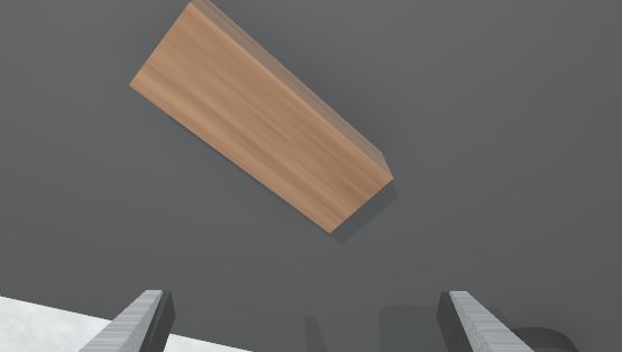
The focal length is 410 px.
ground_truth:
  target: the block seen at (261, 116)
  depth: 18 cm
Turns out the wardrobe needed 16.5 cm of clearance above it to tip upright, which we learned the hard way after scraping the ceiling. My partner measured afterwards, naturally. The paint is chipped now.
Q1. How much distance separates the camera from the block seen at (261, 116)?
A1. 18 cm.

